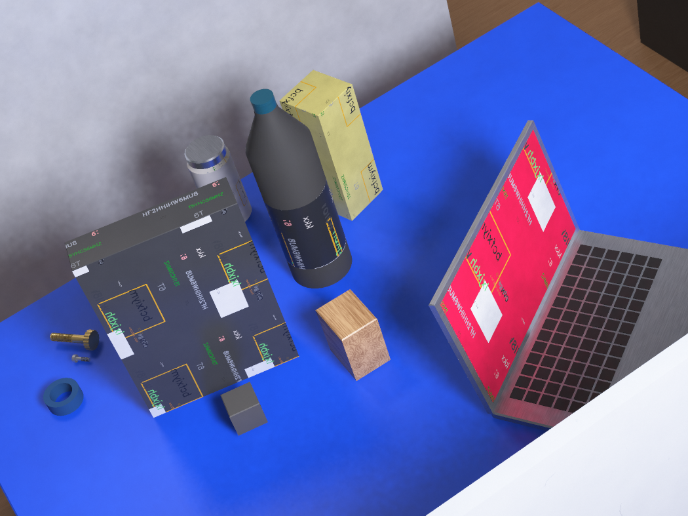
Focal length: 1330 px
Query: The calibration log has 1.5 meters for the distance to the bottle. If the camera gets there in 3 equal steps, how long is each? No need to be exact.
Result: It works out to 0.5 meters.
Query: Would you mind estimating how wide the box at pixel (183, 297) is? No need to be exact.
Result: 0.2 meters wide.
